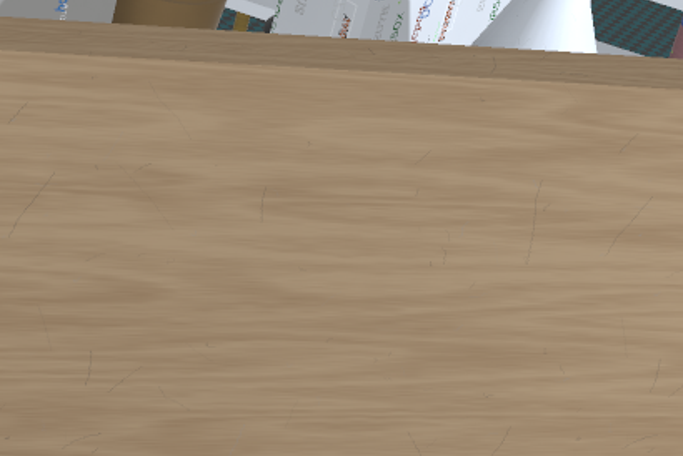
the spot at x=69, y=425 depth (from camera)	757 mm
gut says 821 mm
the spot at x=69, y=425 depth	757 mm
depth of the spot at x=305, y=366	776 mm
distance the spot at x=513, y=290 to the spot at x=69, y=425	139 mm
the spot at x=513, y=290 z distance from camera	788 mm
